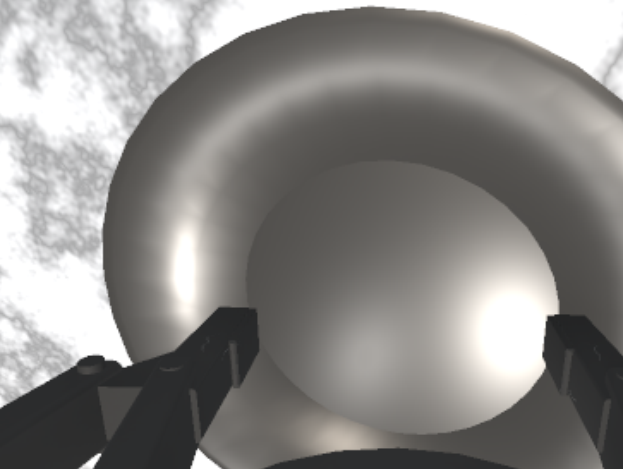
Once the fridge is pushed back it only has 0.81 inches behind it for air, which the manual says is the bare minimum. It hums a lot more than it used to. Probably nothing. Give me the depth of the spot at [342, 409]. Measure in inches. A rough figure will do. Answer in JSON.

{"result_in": 7}

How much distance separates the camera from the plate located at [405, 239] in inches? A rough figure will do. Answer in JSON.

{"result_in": 5}

